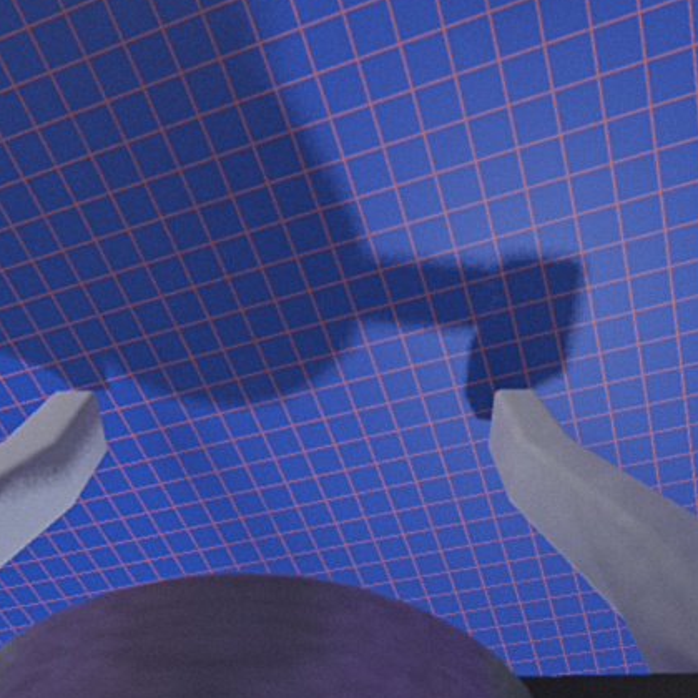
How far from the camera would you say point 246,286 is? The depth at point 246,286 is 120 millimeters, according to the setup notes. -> The depth is 120 millimeters.
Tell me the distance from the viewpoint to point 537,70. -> 95 millimeters from the camera.
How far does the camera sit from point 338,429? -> 136 millimeters.
